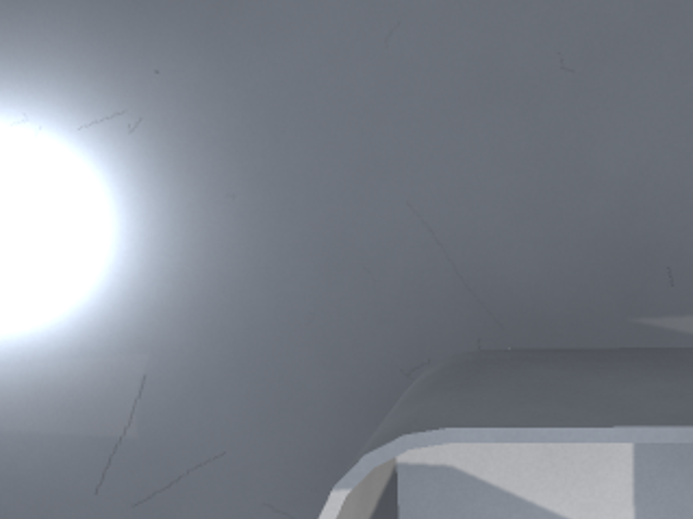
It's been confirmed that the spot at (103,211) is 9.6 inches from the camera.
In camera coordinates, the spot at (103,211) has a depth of 9.6 inches.
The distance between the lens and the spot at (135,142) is 9.5 inches.
